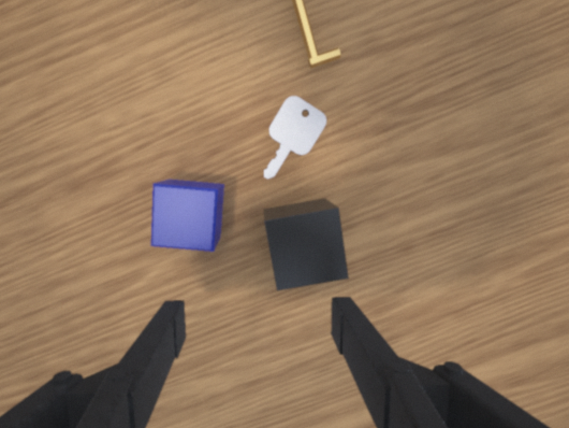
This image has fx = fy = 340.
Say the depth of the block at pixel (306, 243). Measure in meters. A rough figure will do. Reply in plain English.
Estimated at 0.16 m.

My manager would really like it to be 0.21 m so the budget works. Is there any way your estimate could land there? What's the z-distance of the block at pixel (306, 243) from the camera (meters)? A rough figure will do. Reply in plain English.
It's about 0.16 m away.

